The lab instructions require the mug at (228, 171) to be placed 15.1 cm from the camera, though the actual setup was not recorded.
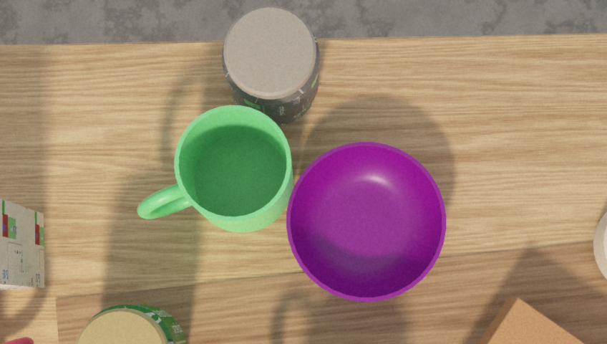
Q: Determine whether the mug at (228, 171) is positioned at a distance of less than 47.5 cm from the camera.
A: No
